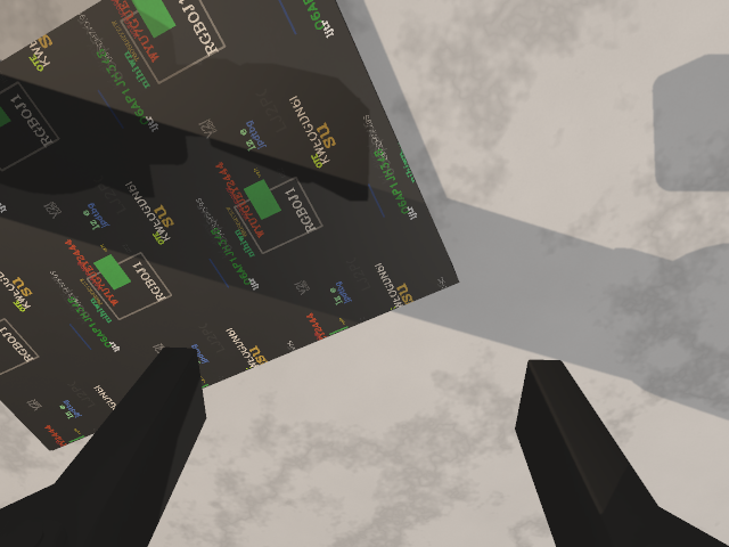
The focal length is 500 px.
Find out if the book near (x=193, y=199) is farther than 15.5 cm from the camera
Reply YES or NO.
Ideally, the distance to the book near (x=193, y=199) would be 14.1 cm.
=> YES
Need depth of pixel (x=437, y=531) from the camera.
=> approx. 28.4 cm
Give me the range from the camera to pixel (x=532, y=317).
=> approx. 22.5 cm
